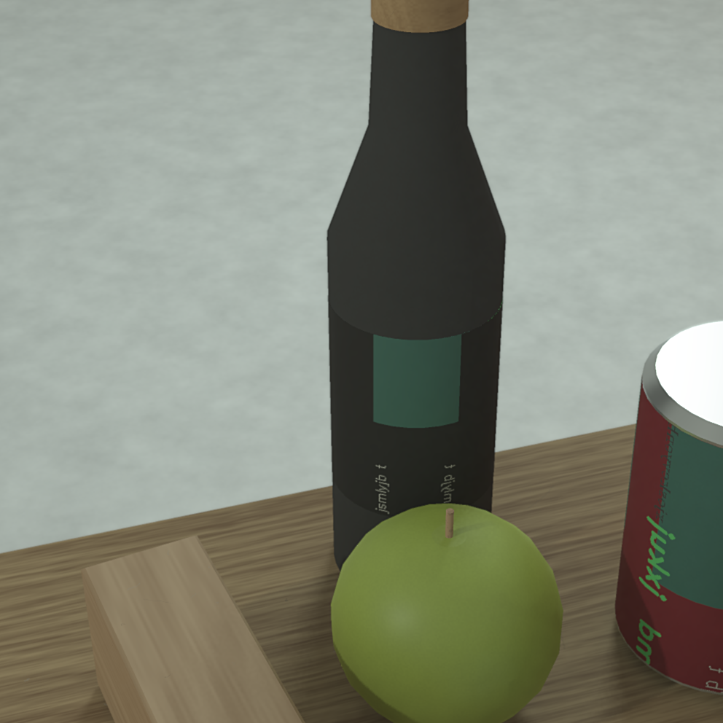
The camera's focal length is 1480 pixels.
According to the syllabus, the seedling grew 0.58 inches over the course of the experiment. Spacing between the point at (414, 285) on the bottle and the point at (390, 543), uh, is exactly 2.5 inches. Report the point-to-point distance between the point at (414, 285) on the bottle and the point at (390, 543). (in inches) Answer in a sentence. A straight line from the point at (414, 285) on the bottle to the point at (390, 543) would be 2.5 inches long.
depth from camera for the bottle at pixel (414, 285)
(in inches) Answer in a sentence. The scene depth at the bottle at pixel (414, 285) is 14.3 inches.
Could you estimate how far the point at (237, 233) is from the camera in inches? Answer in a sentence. The distance between the lens and the point at (237, 233) is 69.1 inches.
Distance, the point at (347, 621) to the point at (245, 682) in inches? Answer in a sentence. Measured point to point, the point at (347, 621) and the point at (245, 682) are 1.3 inches apart.
